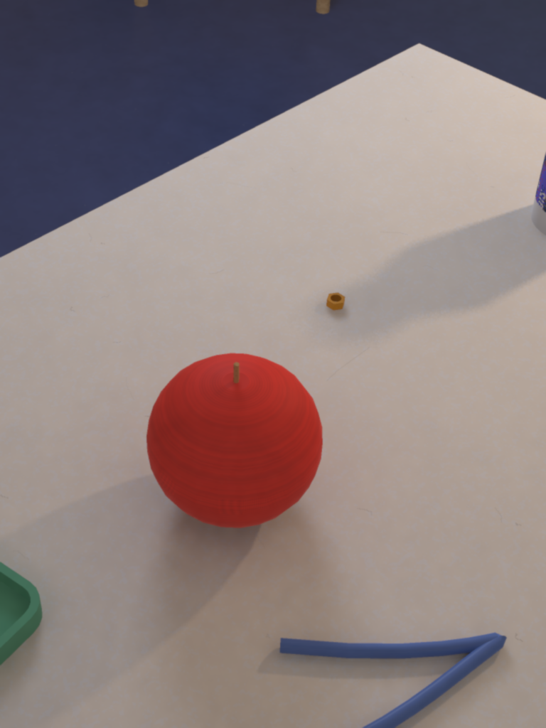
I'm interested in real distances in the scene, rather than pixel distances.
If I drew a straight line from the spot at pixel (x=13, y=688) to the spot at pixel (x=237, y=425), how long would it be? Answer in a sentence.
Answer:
The 3D distance between the spot at pixel (x=13, y=688) and the spot at pixel (x=237, y=425) comes to 142 mm.
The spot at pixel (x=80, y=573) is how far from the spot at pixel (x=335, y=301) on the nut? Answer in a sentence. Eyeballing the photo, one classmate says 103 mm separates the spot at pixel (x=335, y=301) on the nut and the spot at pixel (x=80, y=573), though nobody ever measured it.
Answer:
Going straight from the spot at pixel (x=335, y=301) on the nut to the spot at pixel (x=80, y=573) covers 231 mm.
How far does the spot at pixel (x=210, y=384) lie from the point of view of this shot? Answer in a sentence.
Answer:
The distance from the camera to the spot at pixel (x=210, y=384) is 483 mm.
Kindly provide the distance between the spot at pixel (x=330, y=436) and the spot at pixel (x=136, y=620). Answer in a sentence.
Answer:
The vector from the spot at pixel (x=330, y=436) to the spot at pixel (x=136, y=620) has a length of 143 mm.
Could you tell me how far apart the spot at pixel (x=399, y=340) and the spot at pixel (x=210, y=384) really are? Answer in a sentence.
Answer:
The vector from the spot at pixel (x=399, y=340) to the spot at pixel (x=210, y=384) has a length of 170 mm.
